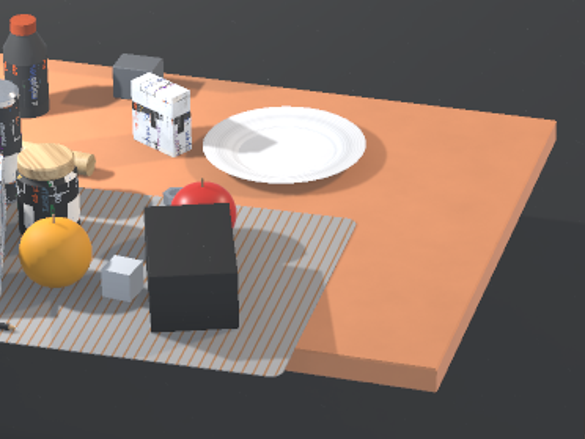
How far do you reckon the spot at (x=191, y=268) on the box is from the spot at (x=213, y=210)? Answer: Approx. 0.12m
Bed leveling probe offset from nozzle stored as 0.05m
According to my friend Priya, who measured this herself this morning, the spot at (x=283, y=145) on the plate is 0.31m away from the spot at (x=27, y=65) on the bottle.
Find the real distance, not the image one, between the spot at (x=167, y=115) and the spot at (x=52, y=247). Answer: Approx. 0.33m
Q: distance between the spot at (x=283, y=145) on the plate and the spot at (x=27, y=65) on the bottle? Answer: 0.31m
